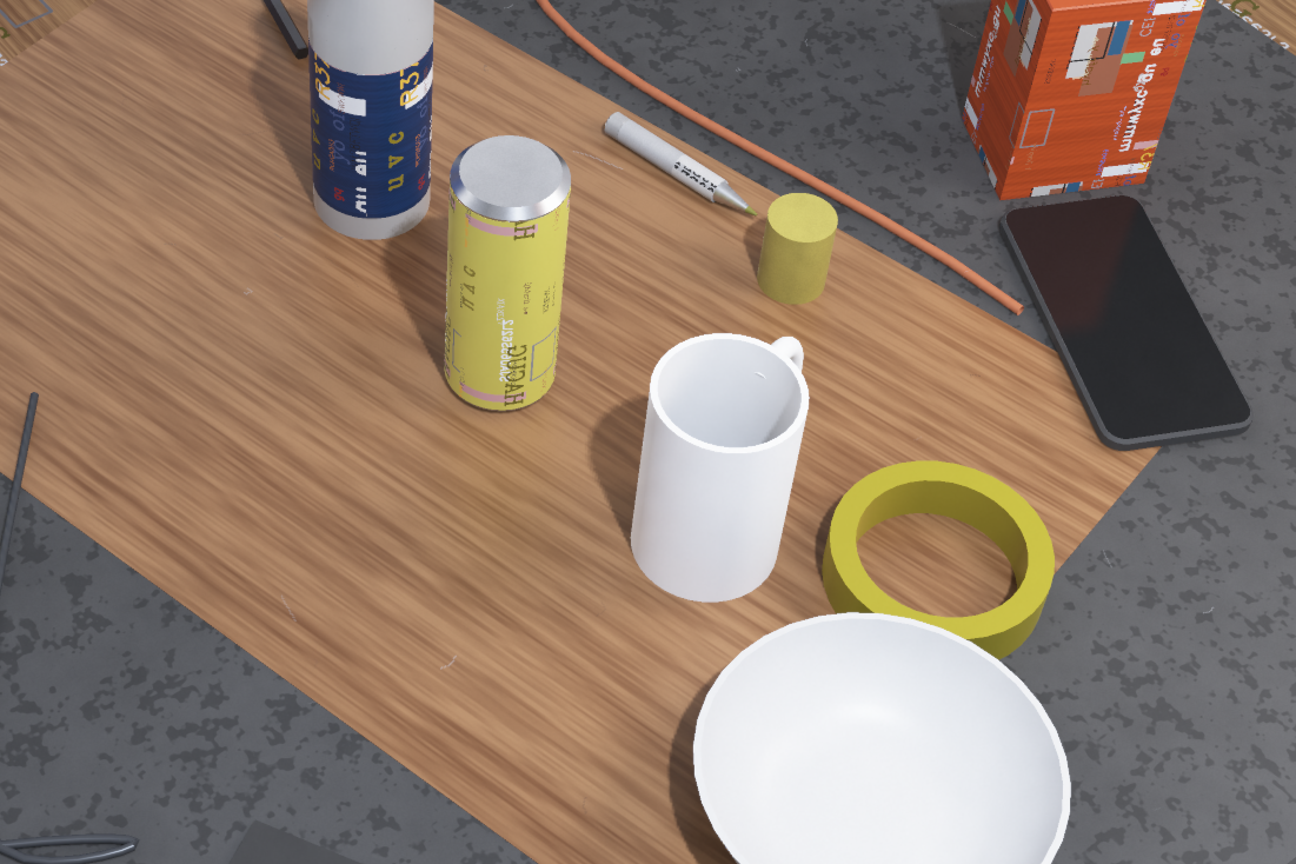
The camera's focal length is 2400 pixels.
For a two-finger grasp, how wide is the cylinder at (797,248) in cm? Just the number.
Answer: 3.2
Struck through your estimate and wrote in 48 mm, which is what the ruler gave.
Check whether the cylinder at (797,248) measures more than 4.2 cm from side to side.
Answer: Yes.
